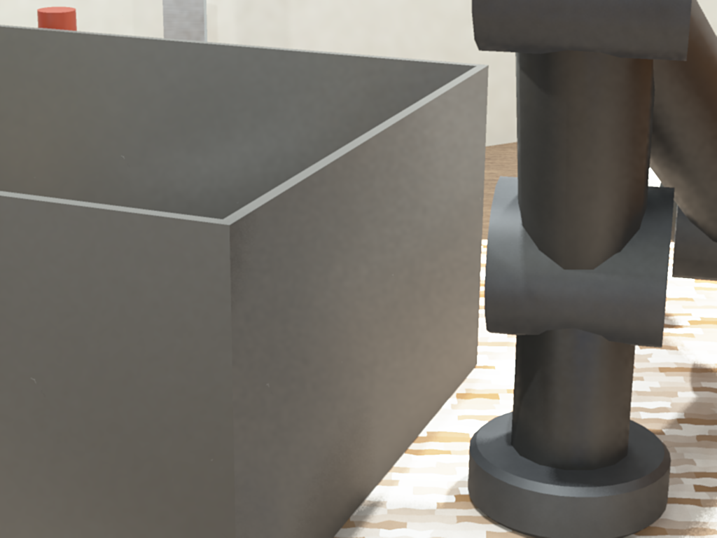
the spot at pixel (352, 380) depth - 0.838 m.
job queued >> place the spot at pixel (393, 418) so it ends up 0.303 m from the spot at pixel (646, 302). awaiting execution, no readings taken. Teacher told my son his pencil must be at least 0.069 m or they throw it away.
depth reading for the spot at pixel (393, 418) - 0.916 m.
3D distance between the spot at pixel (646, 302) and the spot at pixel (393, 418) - 0.192 m.
